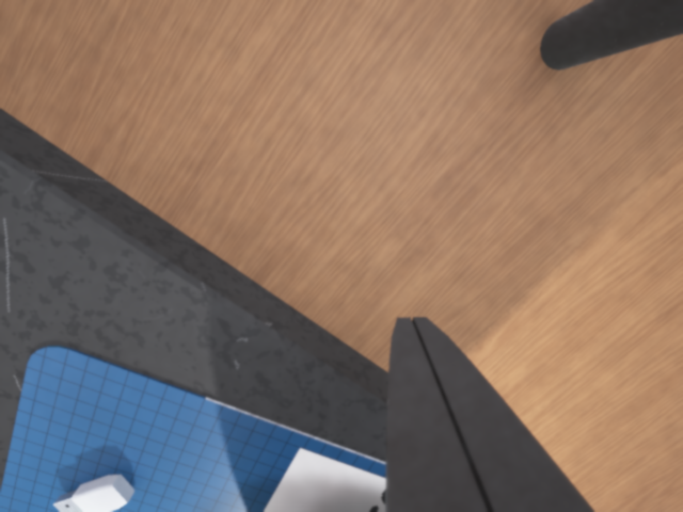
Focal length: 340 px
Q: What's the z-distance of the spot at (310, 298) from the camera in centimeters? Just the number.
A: 83.9
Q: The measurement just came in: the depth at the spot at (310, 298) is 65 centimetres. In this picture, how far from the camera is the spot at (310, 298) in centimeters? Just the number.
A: 65
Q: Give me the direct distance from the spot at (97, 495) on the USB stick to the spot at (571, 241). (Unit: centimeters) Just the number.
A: 71
